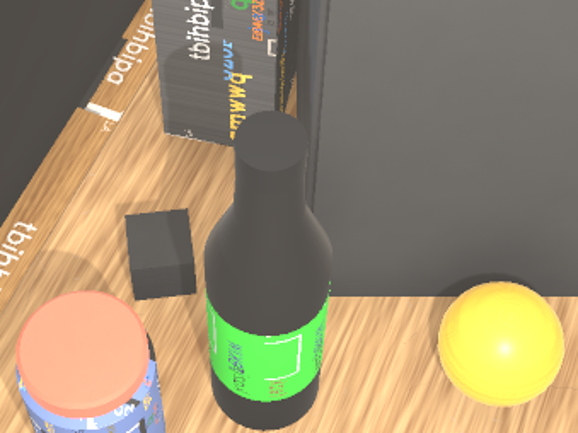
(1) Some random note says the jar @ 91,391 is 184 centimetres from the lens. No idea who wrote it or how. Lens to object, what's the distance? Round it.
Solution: Approximately 58 centimetres
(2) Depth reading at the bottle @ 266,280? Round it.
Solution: Approximately 56 centimetres
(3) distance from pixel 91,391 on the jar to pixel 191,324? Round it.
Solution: Approximately 15 centimetres
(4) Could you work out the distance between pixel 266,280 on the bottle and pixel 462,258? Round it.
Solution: Approximately 17 centimetres
